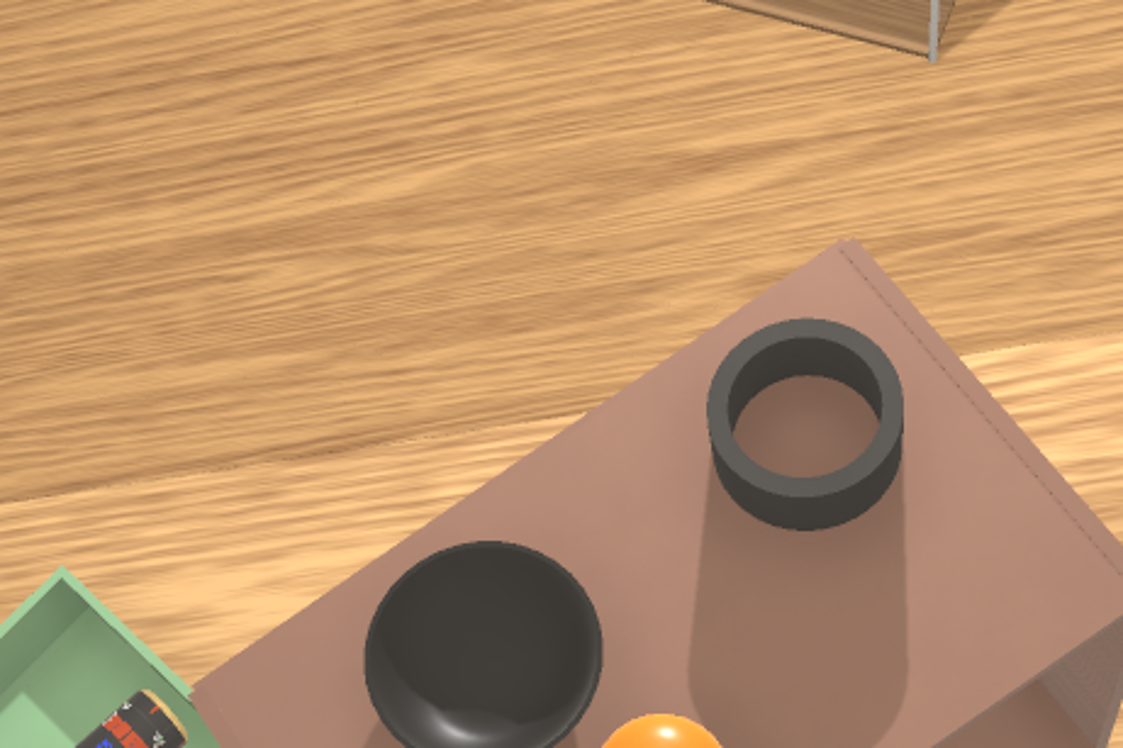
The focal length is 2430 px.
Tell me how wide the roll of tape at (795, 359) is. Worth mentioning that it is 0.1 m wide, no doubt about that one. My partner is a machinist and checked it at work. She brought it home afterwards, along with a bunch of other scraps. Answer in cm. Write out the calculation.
True size = 10.0 cm (from the question)
No estimate is needed, so the answer is 10.0 cm.
